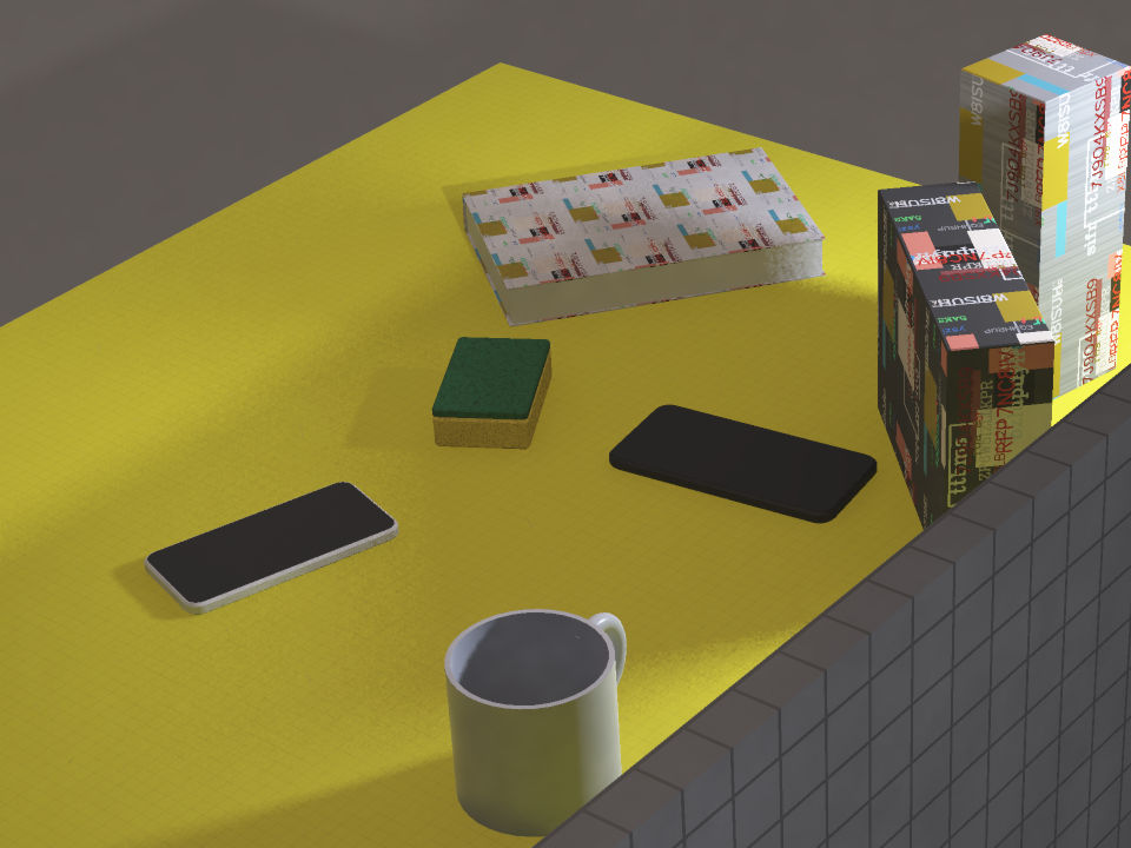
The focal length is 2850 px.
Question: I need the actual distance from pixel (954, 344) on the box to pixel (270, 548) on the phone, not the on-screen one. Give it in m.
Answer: approximately 0.43 m

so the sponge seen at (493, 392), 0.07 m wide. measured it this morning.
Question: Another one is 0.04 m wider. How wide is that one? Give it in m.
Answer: 0.11 m

